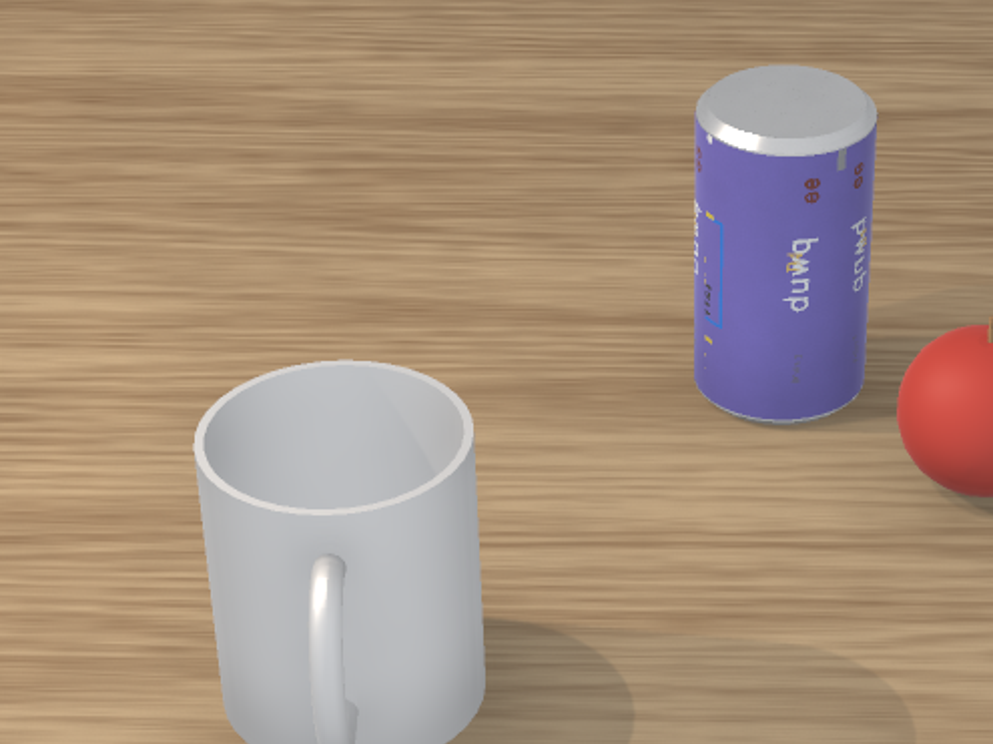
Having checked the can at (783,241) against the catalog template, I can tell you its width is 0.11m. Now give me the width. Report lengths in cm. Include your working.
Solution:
Real size = 11.0 cm (as stated)
There's nothing to calculate: the width is 11.0 cm.
